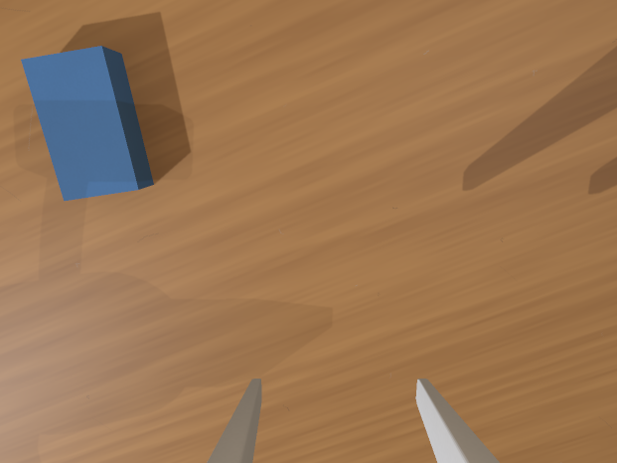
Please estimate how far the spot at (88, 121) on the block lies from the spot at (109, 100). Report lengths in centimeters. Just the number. 1.2
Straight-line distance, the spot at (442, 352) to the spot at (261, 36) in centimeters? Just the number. 16.1
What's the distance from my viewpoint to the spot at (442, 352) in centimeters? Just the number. 19.1
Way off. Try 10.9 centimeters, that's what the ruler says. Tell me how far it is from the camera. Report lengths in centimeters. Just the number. 10.9
